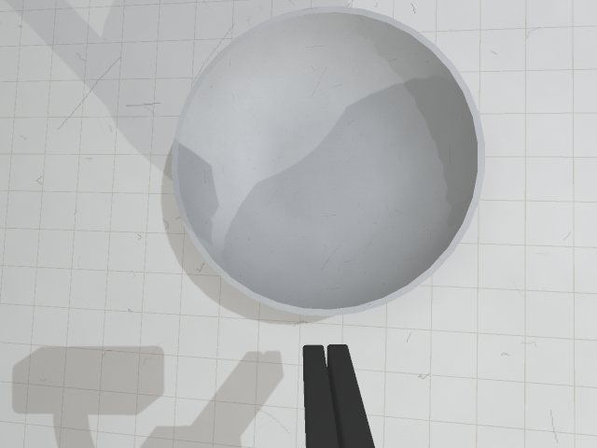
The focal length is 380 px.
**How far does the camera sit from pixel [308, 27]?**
18.4 cm

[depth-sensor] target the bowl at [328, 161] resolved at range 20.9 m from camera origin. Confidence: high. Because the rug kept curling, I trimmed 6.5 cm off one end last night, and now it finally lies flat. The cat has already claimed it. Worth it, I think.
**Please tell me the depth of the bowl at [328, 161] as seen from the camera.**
I think there's been a mix-up: it looks like 20.9 cm, not 20.9 m.

